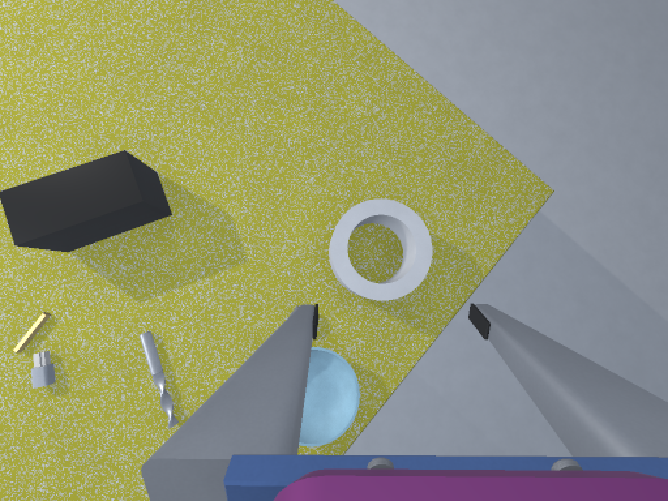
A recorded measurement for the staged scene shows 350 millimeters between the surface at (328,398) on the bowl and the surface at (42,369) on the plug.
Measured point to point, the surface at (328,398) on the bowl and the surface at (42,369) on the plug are 350 millimeters apart.
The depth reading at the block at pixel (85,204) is 329 millimeters.
